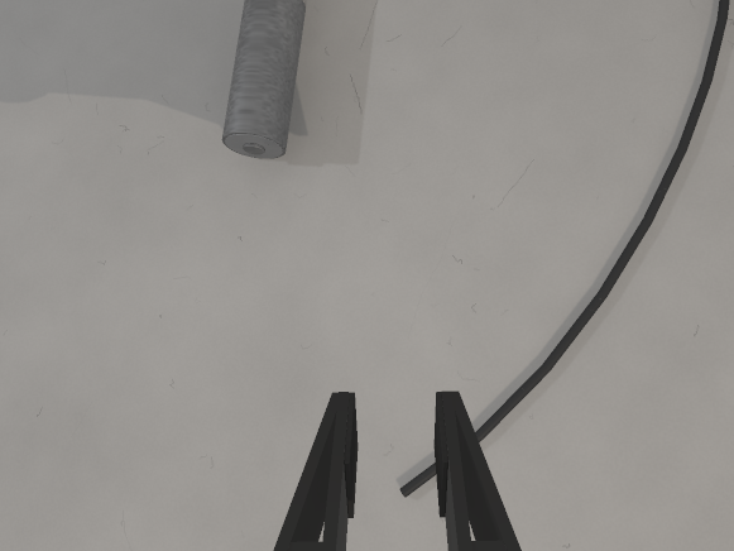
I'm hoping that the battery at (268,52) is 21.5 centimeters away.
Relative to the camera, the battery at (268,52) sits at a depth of 20 centimeters.
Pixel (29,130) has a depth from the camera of 23.4 centimeters.
